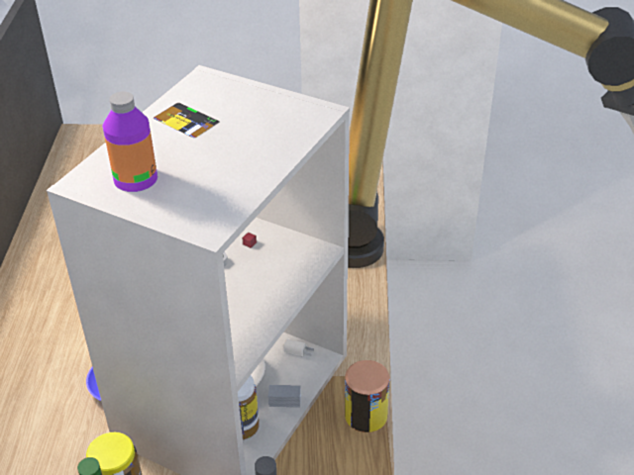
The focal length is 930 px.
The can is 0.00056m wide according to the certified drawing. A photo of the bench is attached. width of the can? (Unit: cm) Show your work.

0.00056m can't be right, so I'll go by the picture.
Distance from the camera ~ 154.0 cm
Endpoints: (345, 396), (387, 396)
Apparent size = 387 - 345 = 42 px
Actual size = distance from the camera * apparent size / focal length = 154.0 * 42 / 930 = 7.0 cm
